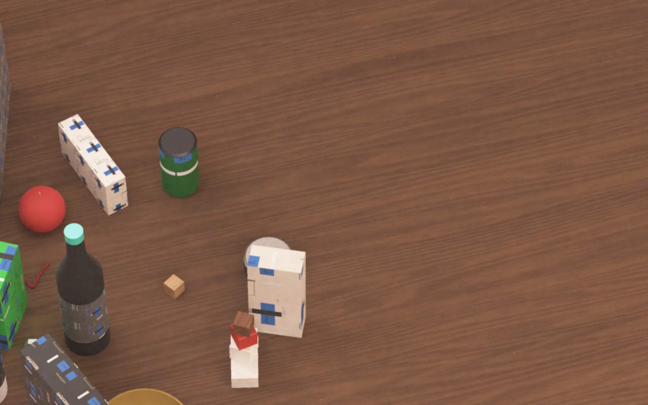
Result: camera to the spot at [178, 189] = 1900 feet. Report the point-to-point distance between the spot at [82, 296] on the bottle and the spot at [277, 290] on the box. Estimated: 1 foot.
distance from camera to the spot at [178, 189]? 1900 feet can't be right. It looks like about 13.6 feet.
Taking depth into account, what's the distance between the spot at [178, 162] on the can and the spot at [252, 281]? It comes to 1 foot.
